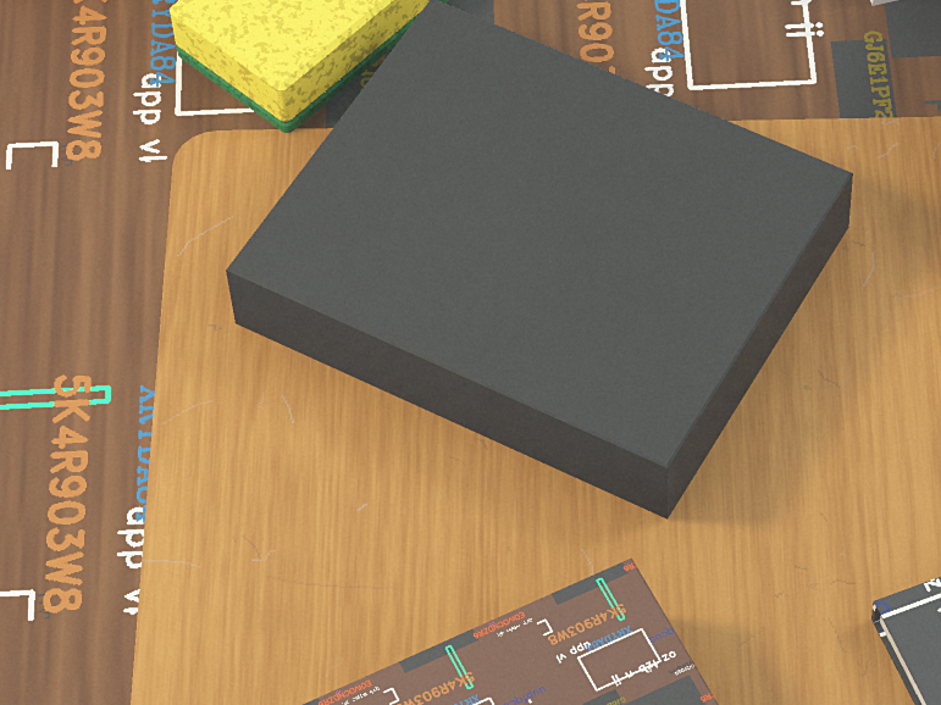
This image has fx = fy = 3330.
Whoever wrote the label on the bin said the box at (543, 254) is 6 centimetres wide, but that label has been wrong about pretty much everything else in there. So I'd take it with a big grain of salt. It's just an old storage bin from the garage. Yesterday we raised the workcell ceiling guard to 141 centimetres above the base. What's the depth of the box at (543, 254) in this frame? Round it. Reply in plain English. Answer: The depth of the box at (543, 254) is 117 centimetres.
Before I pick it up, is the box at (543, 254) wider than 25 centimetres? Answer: No
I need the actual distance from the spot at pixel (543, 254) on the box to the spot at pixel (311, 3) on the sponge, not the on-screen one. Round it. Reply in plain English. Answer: Between the spot at pixel (543, 254) on the box and the spot at pixel (311, 3) on the sponge, the distance is 15 centimetres.
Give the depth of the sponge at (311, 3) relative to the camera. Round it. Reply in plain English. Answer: The depth of the sponge at (311, 3) is 125 centimetres.
